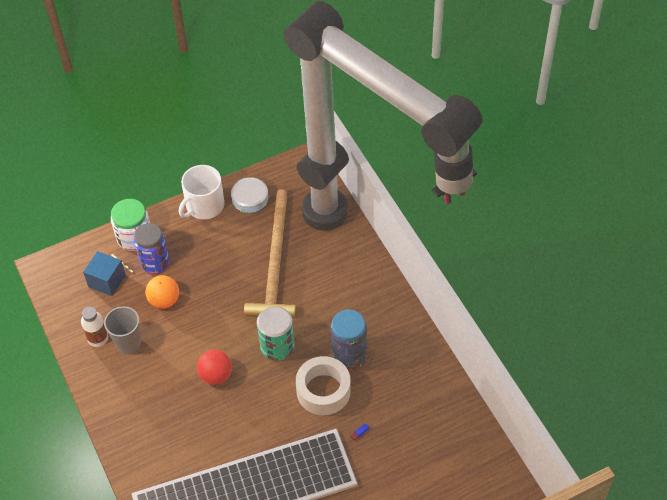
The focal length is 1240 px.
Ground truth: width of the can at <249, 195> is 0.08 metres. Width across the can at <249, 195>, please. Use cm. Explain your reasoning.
Real size = 8.0 cm (as stated)
Answer: 8.0 cm
